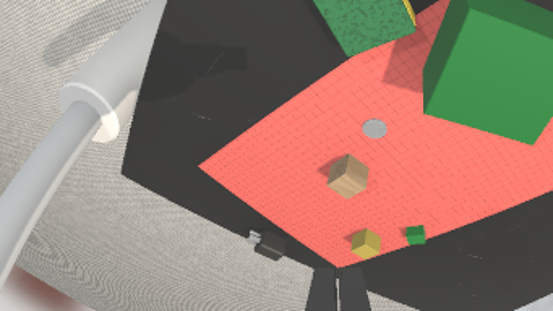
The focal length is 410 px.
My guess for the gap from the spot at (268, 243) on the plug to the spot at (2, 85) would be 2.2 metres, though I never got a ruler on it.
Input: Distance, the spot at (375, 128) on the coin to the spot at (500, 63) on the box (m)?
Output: 0.155
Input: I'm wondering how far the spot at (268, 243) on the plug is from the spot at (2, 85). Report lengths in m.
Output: 1.841
